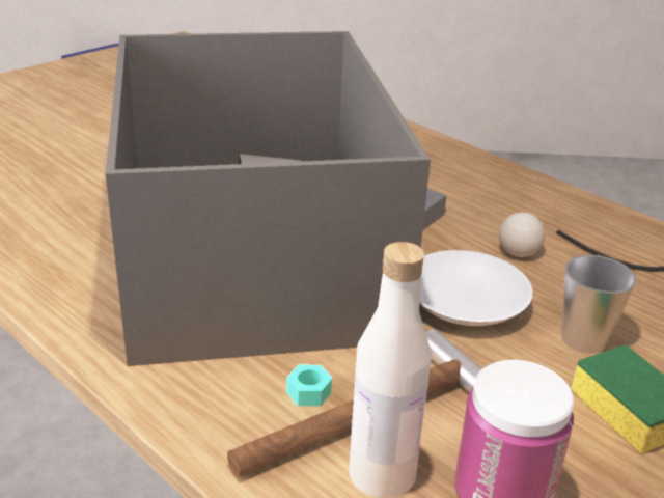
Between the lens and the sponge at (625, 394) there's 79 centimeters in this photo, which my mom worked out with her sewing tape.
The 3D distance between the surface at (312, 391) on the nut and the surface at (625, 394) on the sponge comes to 29 centimeters.
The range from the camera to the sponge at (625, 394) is 79 centimeters.
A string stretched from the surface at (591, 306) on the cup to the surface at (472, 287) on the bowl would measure 17 centimeters.
